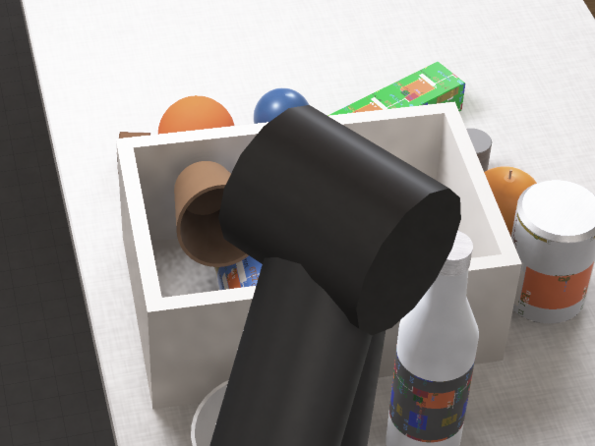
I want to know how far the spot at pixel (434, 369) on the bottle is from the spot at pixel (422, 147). 30 centimeters
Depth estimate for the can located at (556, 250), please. 129.9 centimeters
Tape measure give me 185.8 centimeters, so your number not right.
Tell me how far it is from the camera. 185.8 centimeters
